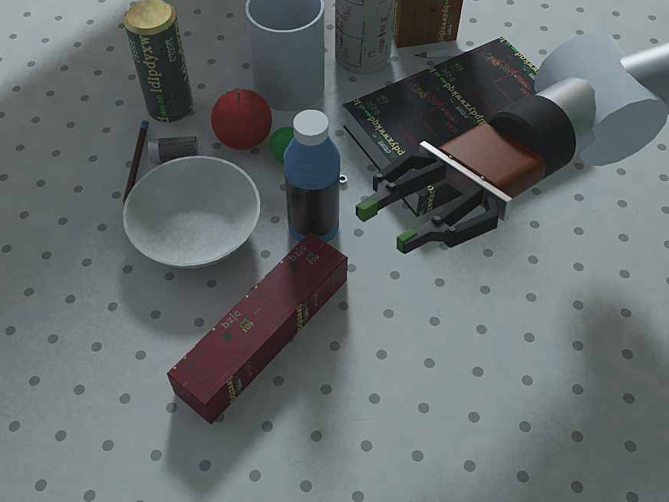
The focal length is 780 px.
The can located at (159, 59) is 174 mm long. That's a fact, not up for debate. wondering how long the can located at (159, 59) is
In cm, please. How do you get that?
True span ≈ 17.4 cm (from the question)
Answer: 17.4 cm
